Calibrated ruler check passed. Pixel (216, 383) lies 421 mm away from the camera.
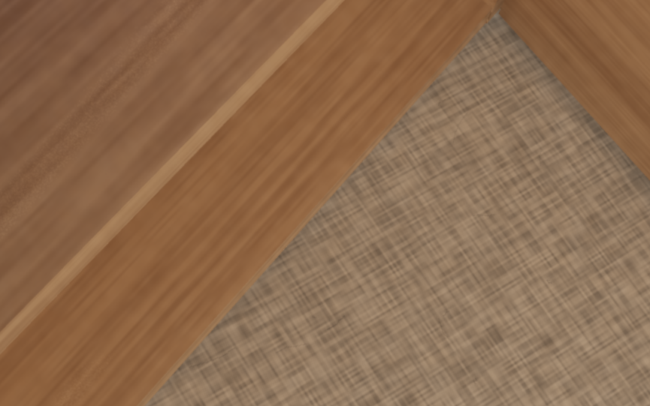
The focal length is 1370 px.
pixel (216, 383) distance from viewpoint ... 421 mm.
